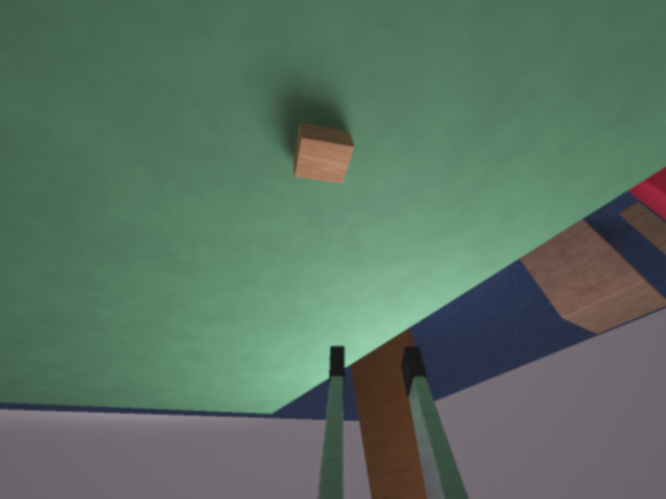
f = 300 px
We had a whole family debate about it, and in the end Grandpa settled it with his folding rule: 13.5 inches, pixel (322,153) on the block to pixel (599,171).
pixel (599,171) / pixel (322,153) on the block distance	13.5 inches
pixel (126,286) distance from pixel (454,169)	17.7 inches
